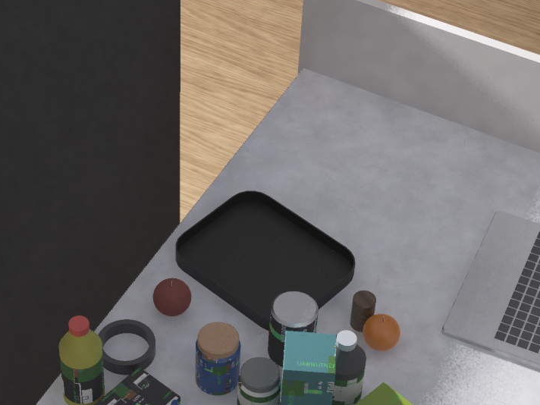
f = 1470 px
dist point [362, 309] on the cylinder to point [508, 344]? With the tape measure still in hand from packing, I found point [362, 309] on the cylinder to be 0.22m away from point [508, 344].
I'll go with the given 0.22m.

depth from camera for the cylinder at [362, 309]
2.12m from the camera.

